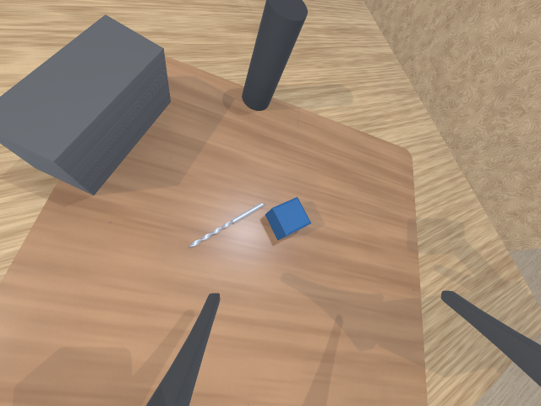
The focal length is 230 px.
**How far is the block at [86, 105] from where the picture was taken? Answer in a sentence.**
The camera is 4.4 inches from the block at [86, 105].

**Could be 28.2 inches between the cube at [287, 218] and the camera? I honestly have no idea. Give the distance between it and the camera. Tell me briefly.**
Around 6 inches.

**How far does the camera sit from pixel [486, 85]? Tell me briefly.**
17 inches.

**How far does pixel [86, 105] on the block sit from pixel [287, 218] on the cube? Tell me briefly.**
Close to 4.9 inches.

